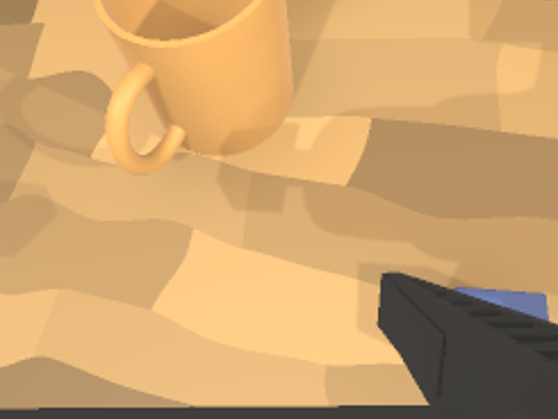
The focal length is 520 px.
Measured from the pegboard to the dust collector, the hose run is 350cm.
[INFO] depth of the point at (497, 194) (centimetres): 27
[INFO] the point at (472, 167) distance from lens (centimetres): 27
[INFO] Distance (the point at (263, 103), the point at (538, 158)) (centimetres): 13
